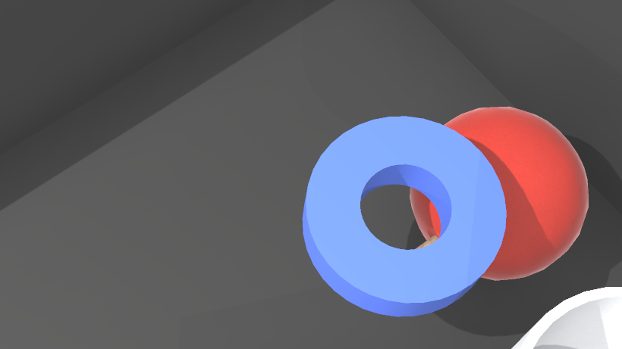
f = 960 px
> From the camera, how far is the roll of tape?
The camera is 340 millimetres from the roll of tape.
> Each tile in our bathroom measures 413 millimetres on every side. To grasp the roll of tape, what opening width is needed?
It's about 69 millimetres across.
